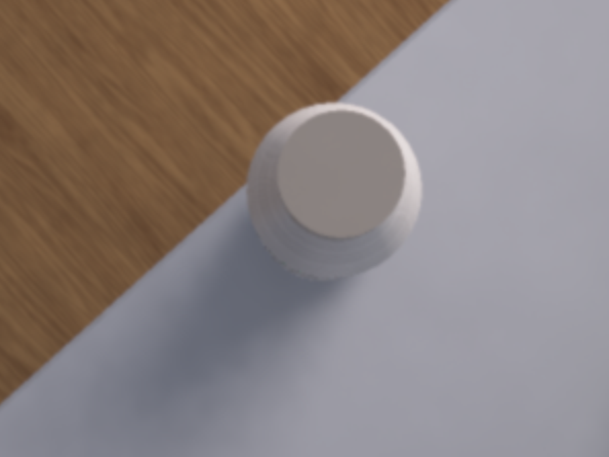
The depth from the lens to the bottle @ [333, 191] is 201mm.
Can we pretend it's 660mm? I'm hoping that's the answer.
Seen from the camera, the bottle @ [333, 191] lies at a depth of 201mm.
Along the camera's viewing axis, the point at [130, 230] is 1010mm out.
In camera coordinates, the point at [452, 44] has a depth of 318mm.
